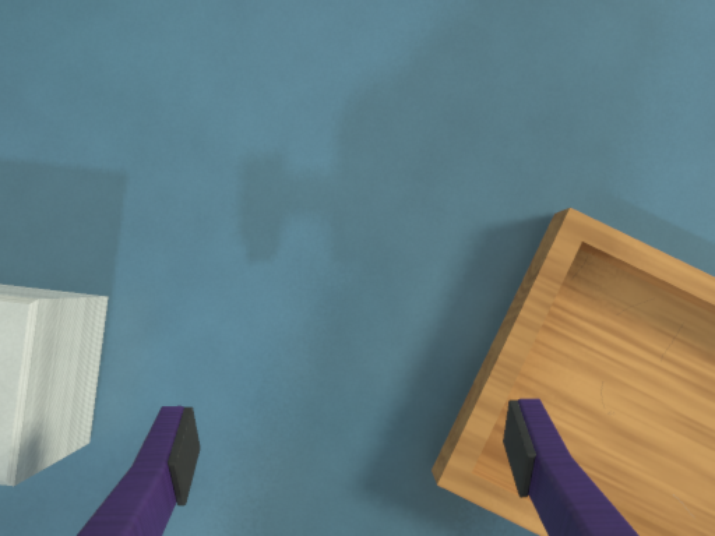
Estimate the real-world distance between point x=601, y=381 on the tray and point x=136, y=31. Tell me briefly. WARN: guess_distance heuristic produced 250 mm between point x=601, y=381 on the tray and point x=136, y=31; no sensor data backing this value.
193 mm or so.
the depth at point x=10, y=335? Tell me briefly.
Depth: 161 mm.
